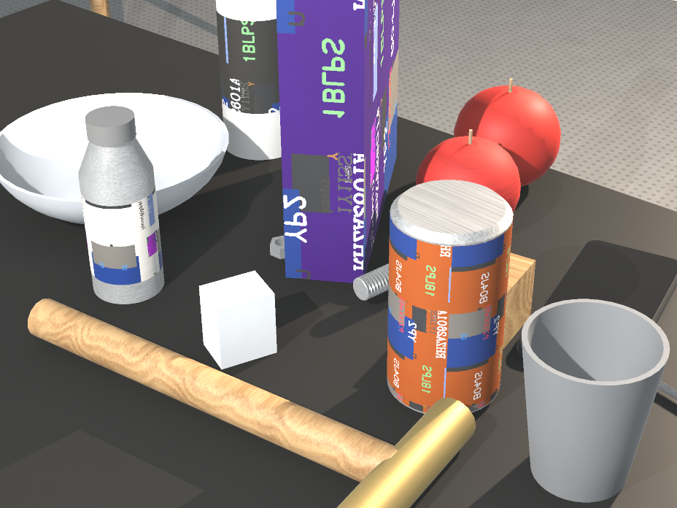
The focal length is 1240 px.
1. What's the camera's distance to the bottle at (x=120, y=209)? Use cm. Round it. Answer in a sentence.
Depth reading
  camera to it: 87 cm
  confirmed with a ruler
You said it's 87 cm.
